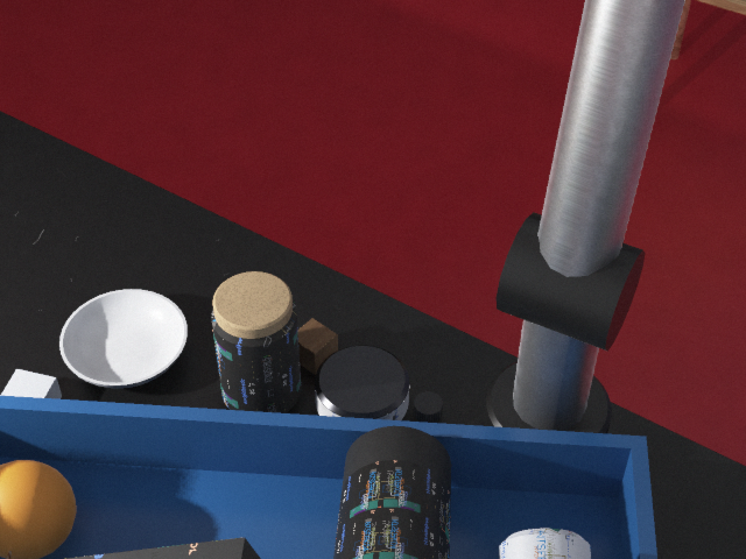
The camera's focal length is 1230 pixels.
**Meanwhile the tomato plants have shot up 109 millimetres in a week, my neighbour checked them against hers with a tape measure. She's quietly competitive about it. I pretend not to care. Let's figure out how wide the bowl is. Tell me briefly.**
About 117 millimetres across.

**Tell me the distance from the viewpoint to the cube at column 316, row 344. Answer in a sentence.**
It's about 1130 millimetres away.

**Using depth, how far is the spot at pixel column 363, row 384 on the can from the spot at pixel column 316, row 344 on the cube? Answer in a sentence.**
I get 66 millimetres.

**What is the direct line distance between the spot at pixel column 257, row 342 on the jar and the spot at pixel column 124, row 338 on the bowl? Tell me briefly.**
Close to 201 millimetres.

